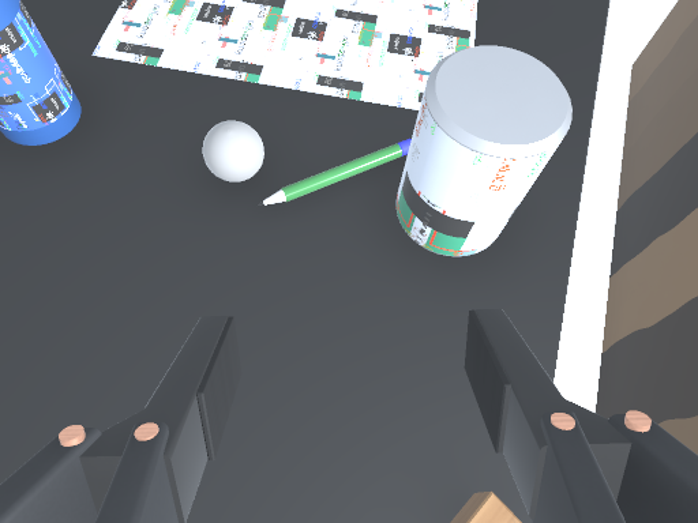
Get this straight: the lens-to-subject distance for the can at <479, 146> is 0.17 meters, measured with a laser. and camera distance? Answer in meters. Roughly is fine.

0.17 meters

